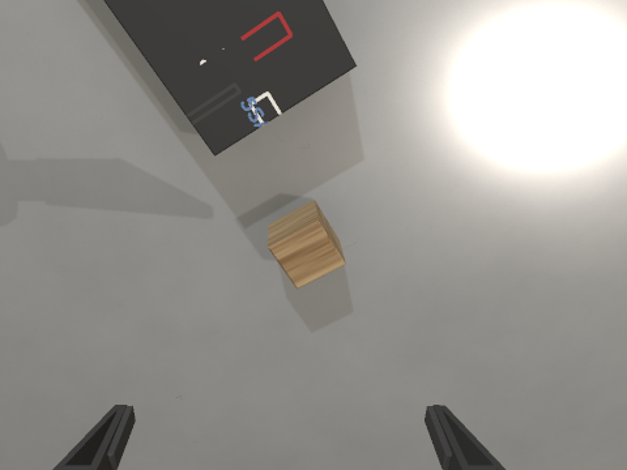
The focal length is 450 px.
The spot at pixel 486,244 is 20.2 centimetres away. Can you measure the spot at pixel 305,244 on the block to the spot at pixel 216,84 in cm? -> 6.5
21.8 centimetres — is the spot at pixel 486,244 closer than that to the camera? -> yes
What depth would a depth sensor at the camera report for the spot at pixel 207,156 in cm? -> 17.5
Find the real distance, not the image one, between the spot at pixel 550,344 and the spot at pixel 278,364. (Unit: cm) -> 13.4
